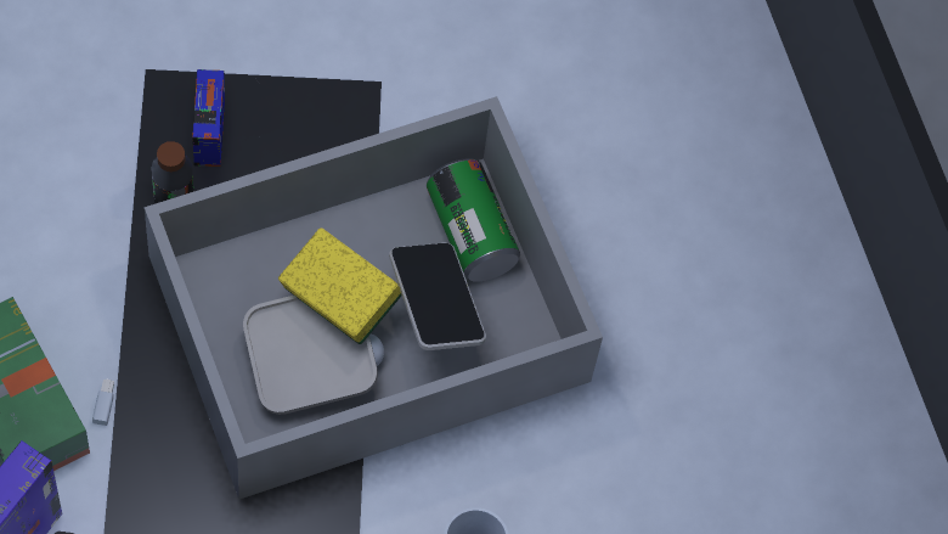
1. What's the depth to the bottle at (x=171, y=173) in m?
2.98 m
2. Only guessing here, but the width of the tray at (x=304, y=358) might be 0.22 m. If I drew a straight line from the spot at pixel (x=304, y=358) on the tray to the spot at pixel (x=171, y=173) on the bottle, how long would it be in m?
0.24 m
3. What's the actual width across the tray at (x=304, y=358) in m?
0.11 m
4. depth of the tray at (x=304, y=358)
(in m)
2.96 m
